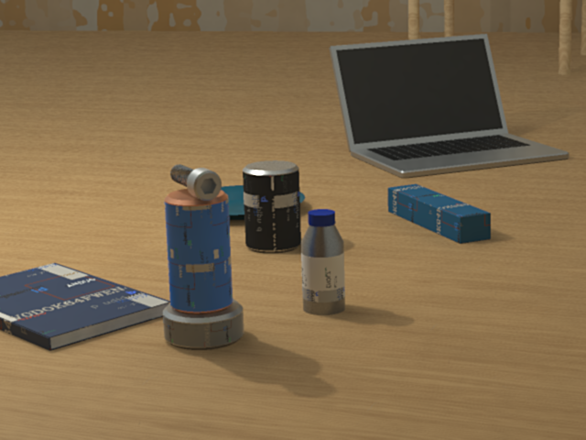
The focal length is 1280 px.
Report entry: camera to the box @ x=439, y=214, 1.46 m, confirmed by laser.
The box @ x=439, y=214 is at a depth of 1.46 m.
